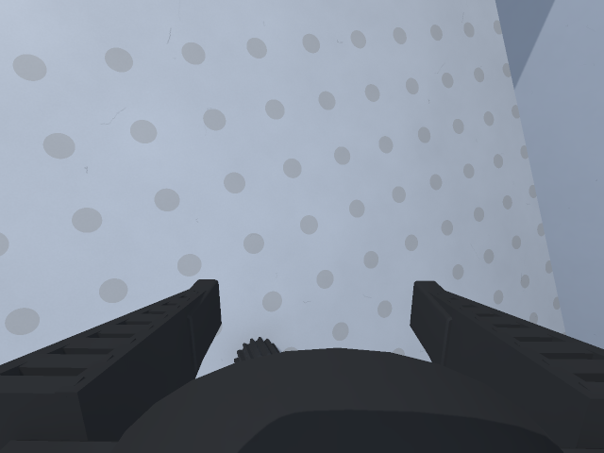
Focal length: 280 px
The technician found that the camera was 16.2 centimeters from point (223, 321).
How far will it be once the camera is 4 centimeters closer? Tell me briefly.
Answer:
That would be 12.2 centimeters.
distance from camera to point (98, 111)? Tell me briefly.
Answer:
Relative to the camera, point (98, 111) sits at a depth of 14.2 centimeters.
